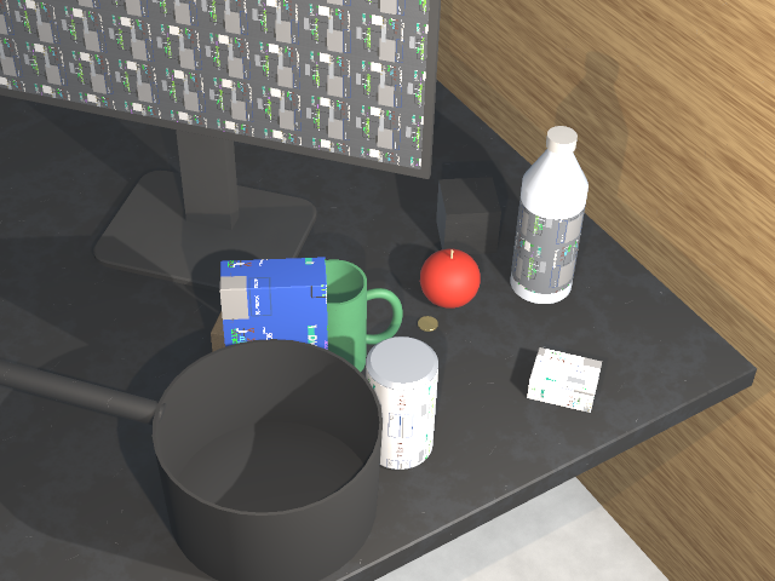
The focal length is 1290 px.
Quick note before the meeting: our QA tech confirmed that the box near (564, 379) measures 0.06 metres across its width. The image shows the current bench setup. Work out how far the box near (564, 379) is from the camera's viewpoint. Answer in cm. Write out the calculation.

Physical span ≈ 6.0 cm (as stated)
Opposite edges: (532, 372), (596, 387)
Span in the image = √((596 − 532)² + (387 − 372)²) = 66 px
Depth = focal length × physical span / span in the image = 1290 × 6.0 / 66 = 117.3 cm
